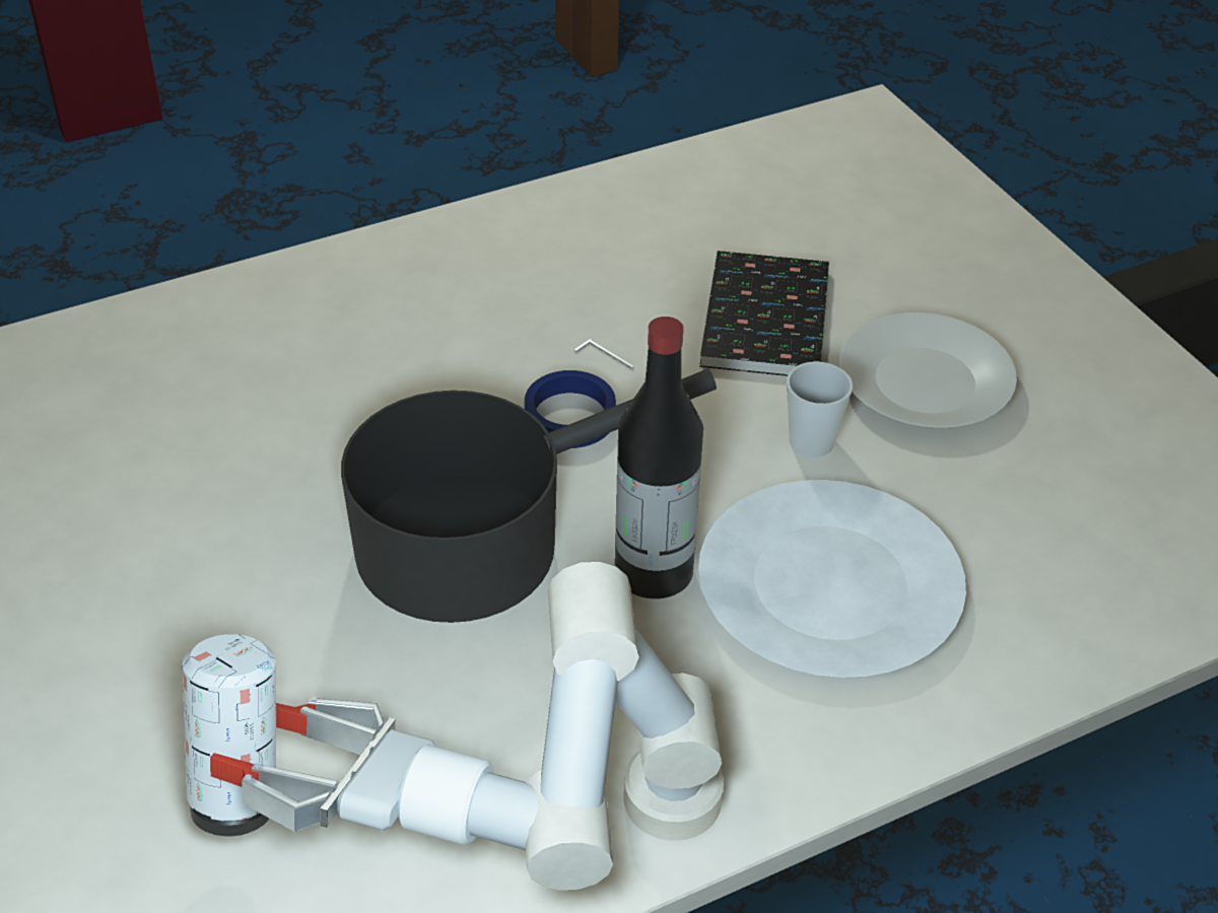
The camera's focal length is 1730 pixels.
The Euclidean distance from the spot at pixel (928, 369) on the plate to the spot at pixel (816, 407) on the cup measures 21 centimeters.
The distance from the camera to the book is 192 centimeters.
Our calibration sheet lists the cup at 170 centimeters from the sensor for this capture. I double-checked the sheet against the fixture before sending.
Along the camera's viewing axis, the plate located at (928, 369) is 186 centimeters out.
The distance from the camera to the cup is 170 centimeters.
